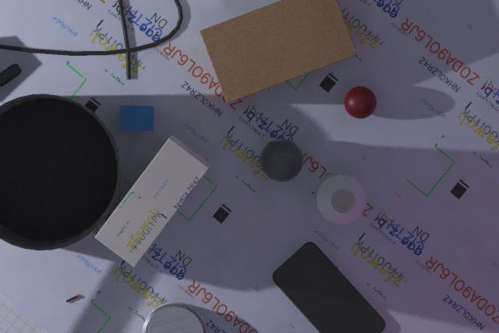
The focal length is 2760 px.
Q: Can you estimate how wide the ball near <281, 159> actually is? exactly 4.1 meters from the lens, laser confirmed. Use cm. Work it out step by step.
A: Distance = 410.0 cm (given)
Endpoints: (260, 159), (302, 159)
Span in pixels = 302 - 260 = 42 px
Actual span = distance * span in pixels / focal length = 410.0 * 42 / 2760 = 6.2 cm
